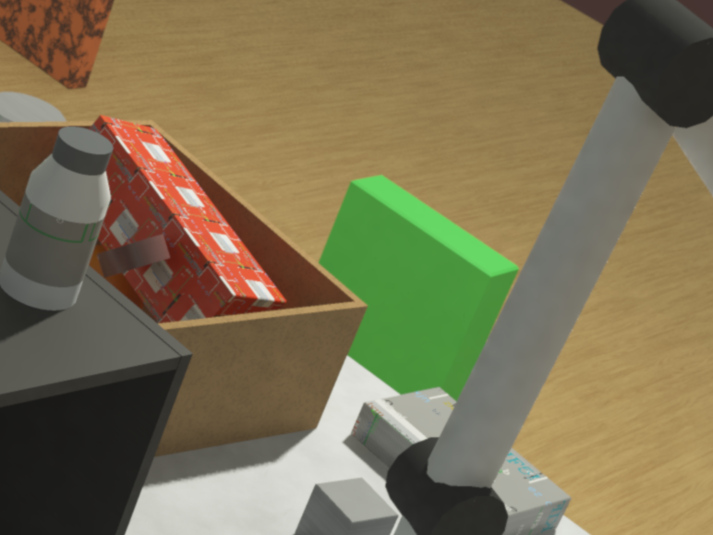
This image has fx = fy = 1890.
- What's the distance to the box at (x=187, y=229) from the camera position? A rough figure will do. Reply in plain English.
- 147 centimeters from the camera.
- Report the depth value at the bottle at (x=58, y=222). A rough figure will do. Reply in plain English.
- The depth is 100 centimeters.
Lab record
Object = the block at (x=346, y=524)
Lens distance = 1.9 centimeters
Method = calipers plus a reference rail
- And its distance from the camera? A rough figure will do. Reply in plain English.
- About 135 centimeters, going by the photo. Is 1.9 centimeters a typo?
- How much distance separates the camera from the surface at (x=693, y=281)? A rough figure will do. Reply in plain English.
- I'd estimate 459 centimeters.
